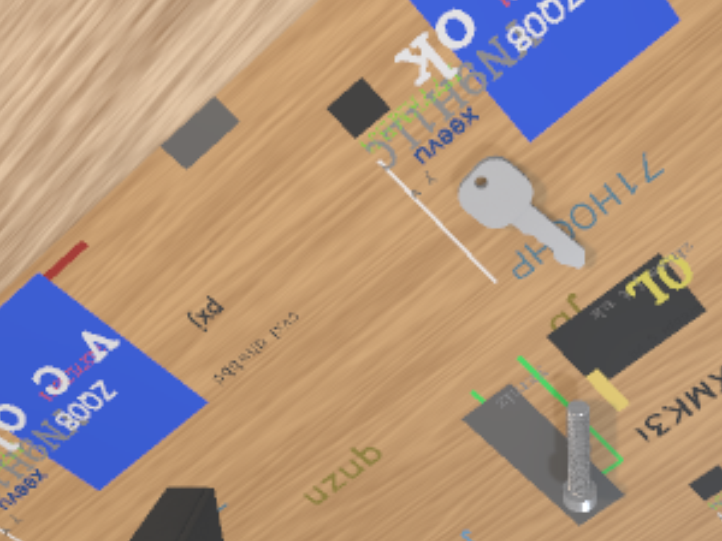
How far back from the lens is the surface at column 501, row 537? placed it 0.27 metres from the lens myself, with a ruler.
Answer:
0.27 metres
